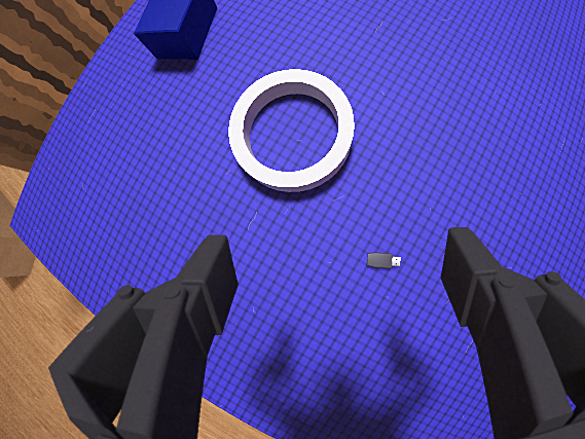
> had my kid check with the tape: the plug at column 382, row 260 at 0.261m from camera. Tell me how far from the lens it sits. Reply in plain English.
Relative to the camera, the plug at column 382, row 260 sits at a depth of 0.261m.
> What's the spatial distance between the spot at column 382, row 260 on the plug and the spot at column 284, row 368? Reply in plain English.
Between the spot at column 382, row 260 on the plug and the spot at column 284, row 368, the distance is 0.123m.
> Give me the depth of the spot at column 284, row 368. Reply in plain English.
The spot at column 284, row 368 has a depth from the camera of 0.269m.
